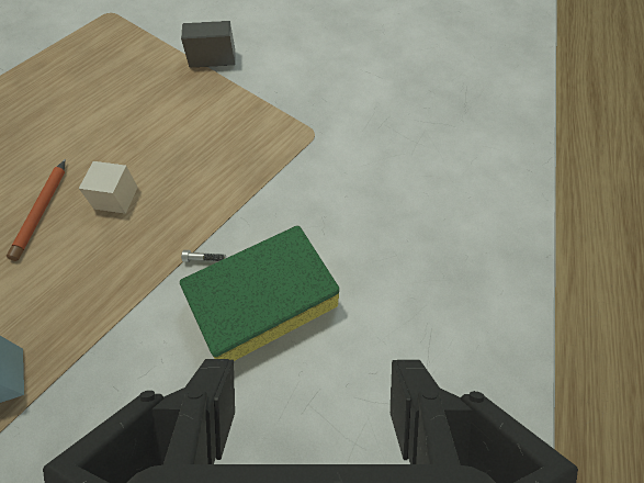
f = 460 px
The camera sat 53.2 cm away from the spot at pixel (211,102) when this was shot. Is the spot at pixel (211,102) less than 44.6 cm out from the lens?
Nope.

